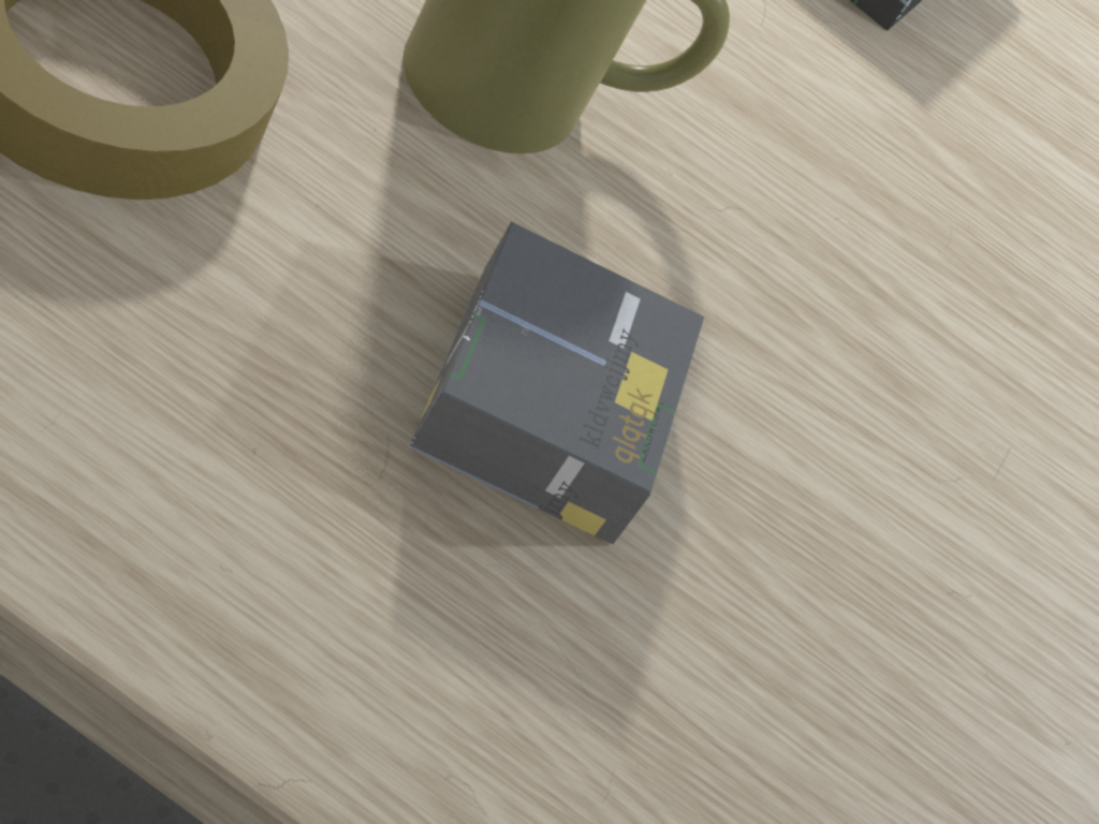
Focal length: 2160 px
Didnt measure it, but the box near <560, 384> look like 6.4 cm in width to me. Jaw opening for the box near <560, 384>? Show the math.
Distance: about 67.8 cm
Edge pixels: (456, 332), (667, 433)
Span in pixels = sqrt((667 - 456)^2 + (433 - 332)^2) = 234 px
Actual span = distance * span in pixels / focal length = 67.8 * 234 / 2160 = 7.3 cm
